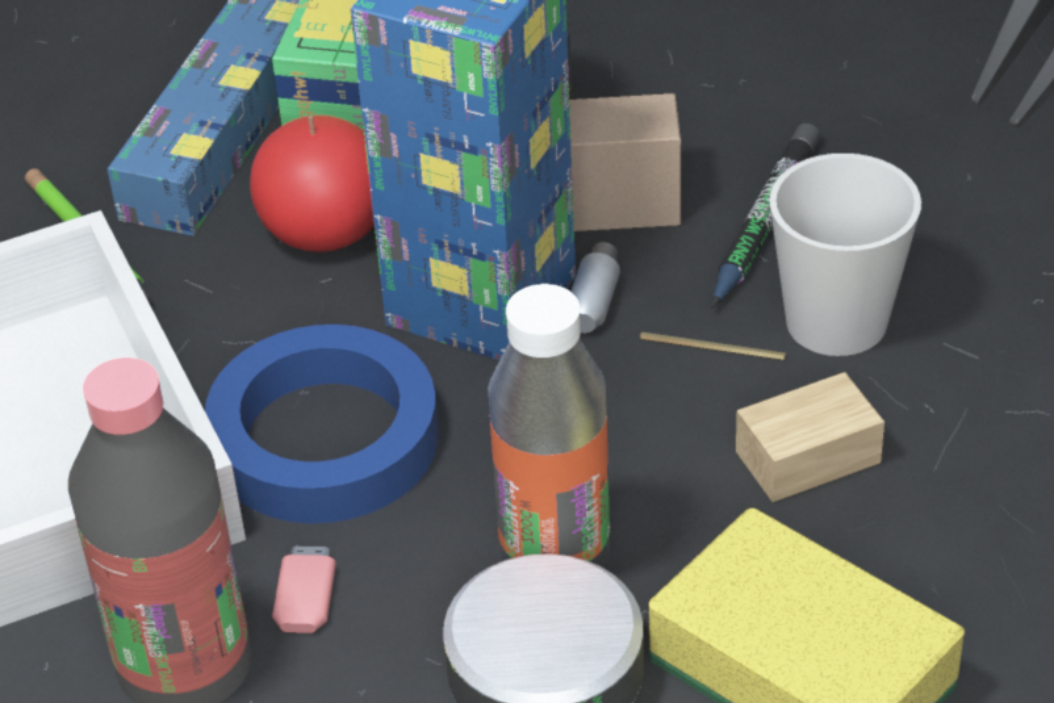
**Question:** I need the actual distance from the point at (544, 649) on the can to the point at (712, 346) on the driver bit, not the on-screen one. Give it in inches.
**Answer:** ~9.1 in

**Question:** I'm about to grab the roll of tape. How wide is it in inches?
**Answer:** ~4.1 in

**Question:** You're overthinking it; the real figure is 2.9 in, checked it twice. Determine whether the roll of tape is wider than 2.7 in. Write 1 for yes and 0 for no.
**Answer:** 1

